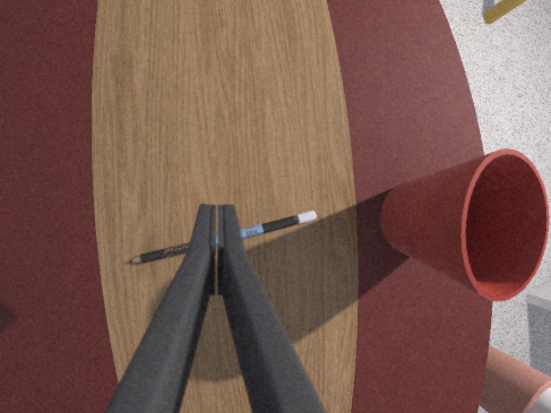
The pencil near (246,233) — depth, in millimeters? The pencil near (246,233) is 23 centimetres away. 230 millimeters
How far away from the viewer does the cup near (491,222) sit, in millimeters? 199 millimeters
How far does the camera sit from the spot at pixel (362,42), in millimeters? 251 millimeters
